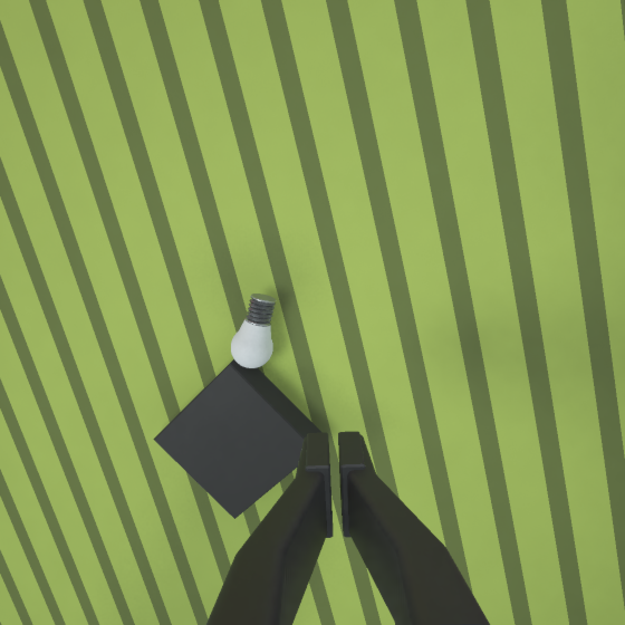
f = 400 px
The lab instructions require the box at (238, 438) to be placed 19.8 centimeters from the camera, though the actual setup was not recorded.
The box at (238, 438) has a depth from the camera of 22.3 centimeters.
